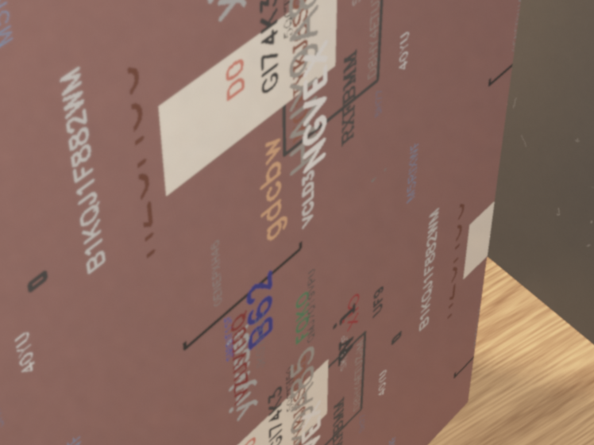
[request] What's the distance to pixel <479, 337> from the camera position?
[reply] Around 482 millimetres.
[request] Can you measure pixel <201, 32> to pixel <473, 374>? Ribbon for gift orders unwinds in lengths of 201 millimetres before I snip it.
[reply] Roughly 248 millimetres in a straight line.
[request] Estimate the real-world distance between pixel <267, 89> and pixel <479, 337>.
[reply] 227 millimetres or so.
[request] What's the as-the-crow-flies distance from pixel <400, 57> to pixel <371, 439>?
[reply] Roughly 135 millimetres in a straight line.
